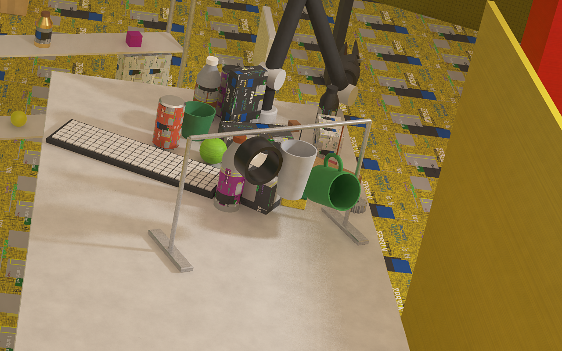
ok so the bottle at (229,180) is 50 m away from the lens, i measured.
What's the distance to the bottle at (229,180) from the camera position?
About 3.18 m, going by the photo. Is 50 m a typo?

